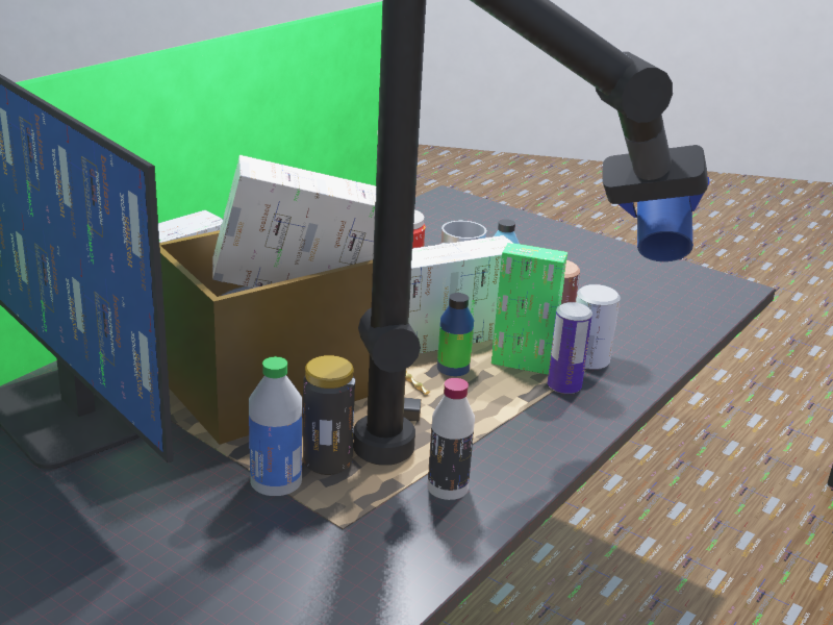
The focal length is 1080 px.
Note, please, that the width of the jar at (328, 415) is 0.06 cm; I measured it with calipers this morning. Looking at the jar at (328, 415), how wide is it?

That 0.06 cm doesn't fit this picture. I'd estimate 0.06 m.

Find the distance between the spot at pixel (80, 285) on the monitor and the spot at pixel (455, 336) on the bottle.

Estimated: 0.57 m.

